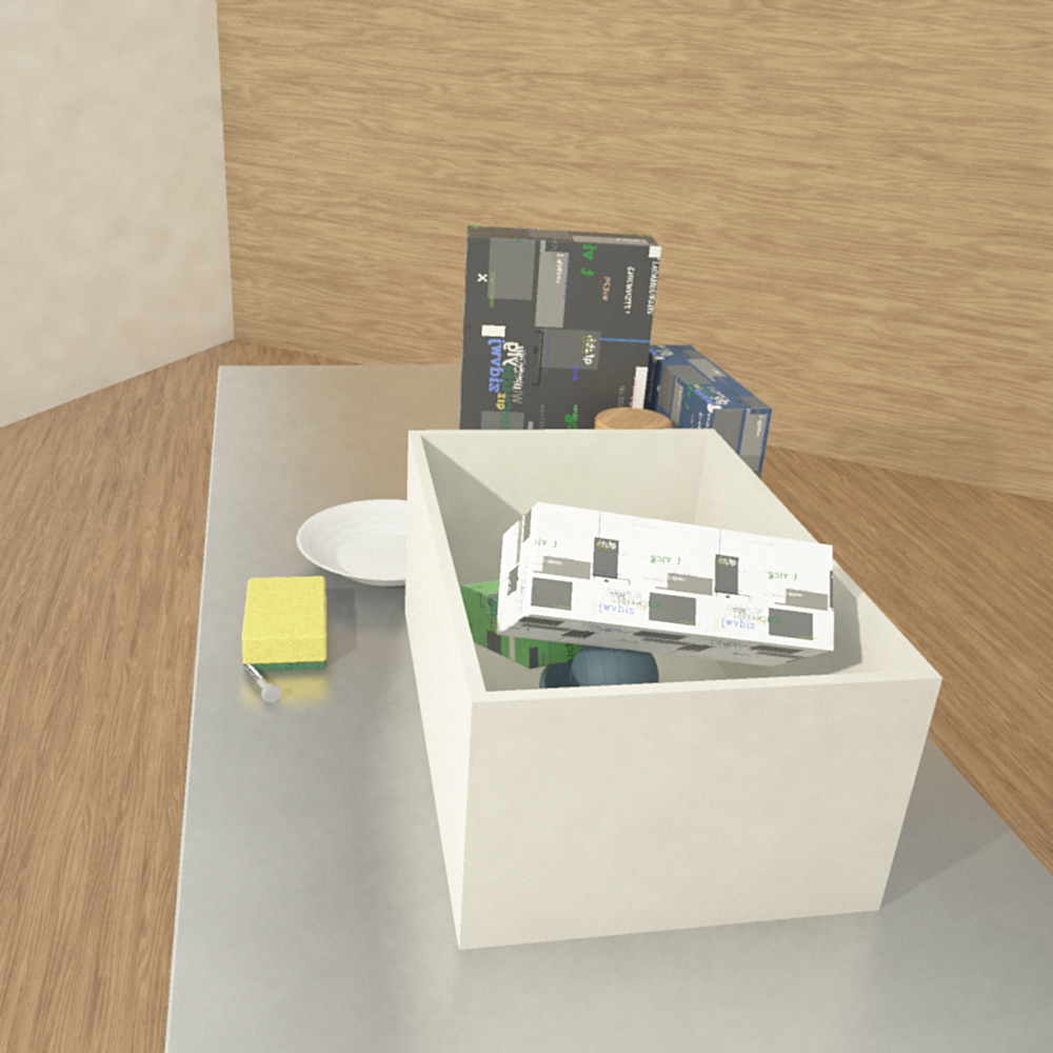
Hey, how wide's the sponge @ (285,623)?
Somewhere near 64 mm.
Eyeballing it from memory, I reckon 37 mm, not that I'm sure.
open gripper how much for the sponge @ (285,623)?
Close to 64 mm.
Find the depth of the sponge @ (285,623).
Around 868 mm.
